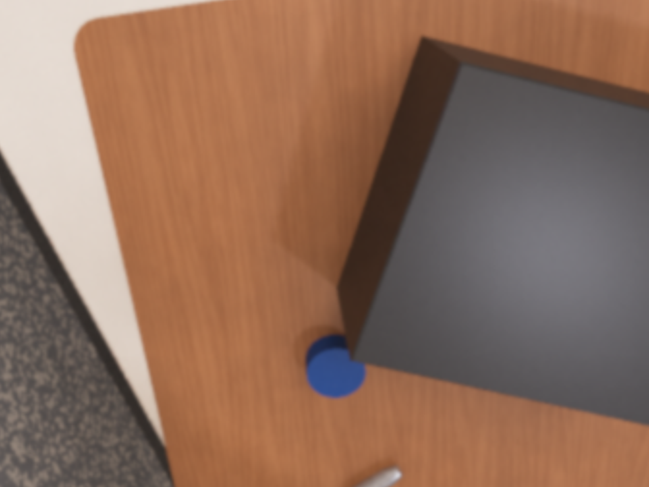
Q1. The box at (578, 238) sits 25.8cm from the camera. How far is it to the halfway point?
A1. 12.9cm.

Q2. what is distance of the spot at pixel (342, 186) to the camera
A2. 31.1cm.

